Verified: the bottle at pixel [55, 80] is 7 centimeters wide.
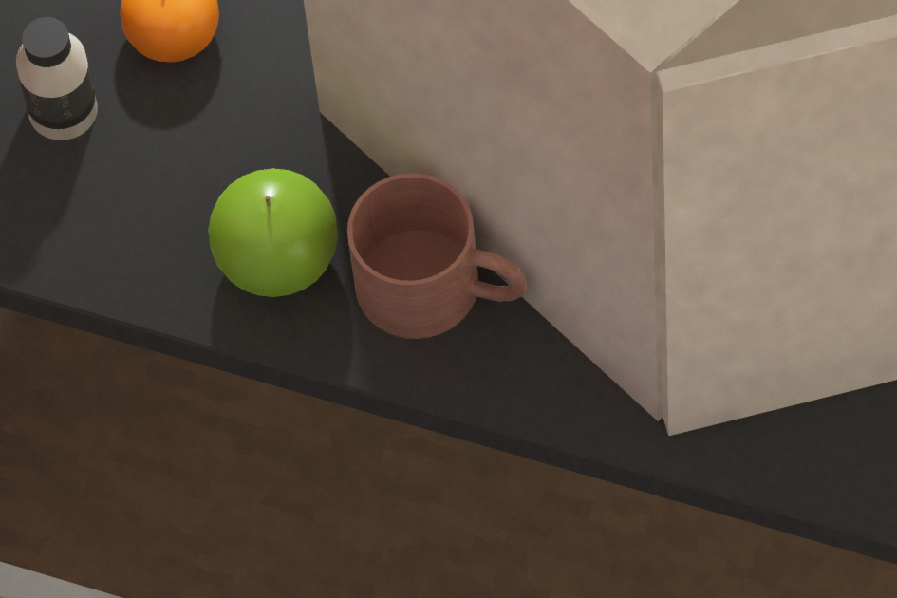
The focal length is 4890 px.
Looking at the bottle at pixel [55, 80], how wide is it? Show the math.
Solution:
True span = 7.0 cm (as stated)
No estimate is needed, so the answer is 7.0 cm.
